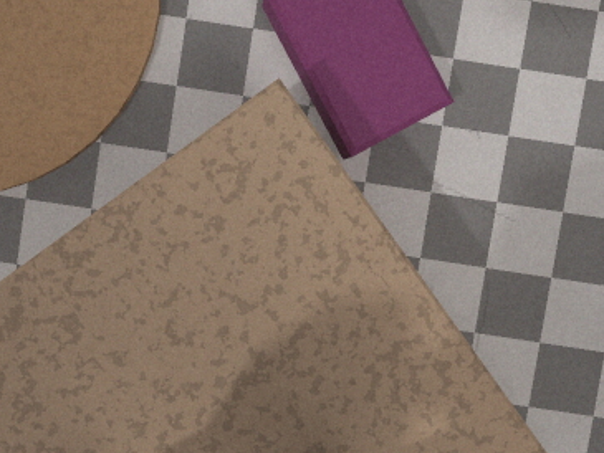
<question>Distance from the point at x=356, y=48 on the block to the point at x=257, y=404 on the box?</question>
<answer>8.2 cm</answer>
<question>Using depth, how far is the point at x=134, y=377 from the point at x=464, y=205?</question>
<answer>9.5 cm</answer>
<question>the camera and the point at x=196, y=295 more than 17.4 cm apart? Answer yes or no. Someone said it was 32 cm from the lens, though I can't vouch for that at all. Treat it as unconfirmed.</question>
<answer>no</answer>
